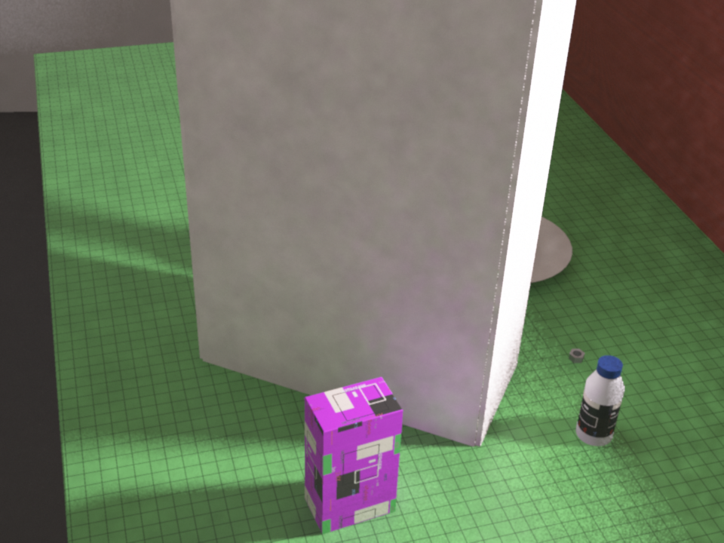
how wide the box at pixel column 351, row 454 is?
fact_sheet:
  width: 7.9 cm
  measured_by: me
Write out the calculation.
Physical size ≈ 7.9 cm (your figure)
There's nothing to calculate: the width is 7.9 cm.
